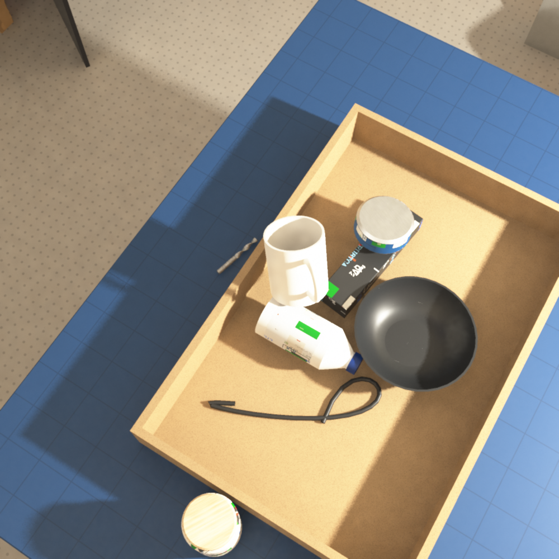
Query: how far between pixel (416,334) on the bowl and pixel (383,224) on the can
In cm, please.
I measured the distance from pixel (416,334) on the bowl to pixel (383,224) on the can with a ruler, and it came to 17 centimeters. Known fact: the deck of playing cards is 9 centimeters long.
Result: Pixel (416,334) on the bowl and pixel (383,224) on the can are 17 centimeters apart.
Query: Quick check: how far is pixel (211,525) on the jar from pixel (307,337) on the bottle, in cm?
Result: In the real scene, pixel (211,525) on the jar and pixel (307,337) on the bottle are separated by 29 centimeters, point to point.
